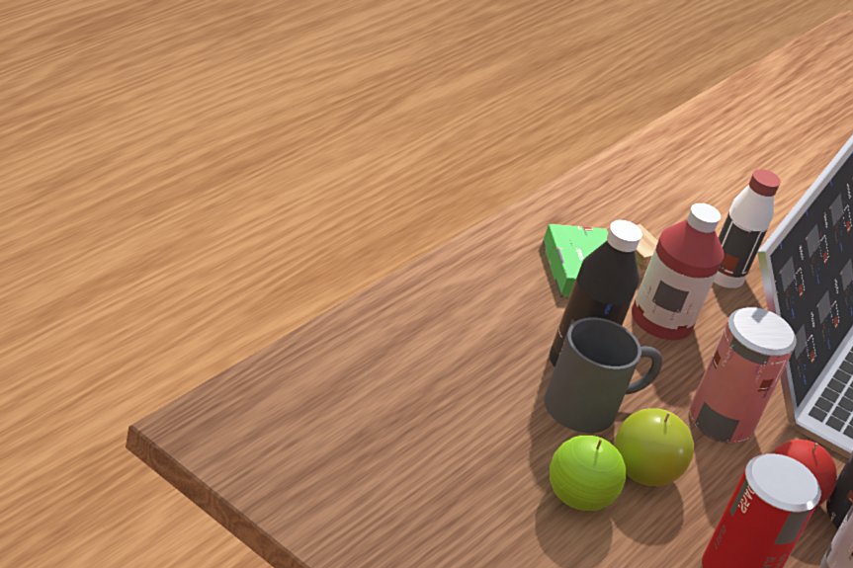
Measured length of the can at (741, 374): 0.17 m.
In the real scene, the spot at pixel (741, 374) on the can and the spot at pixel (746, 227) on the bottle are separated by 0.33 m, point to point.
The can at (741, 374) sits 1.99 m from the camera.
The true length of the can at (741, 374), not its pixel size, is 0.17 m.
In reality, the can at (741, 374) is 0.08 m wide.
